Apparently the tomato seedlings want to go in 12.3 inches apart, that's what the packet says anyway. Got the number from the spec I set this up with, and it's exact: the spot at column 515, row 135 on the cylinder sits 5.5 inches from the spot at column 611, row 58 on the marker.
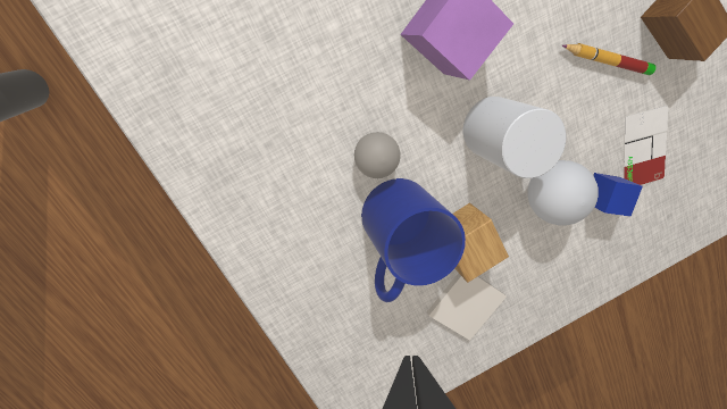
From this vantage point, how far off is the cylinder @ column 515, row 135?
Approx. 13.4 inches.
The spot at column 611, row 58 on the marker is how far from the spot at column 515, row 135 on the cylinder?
5.5 inches.
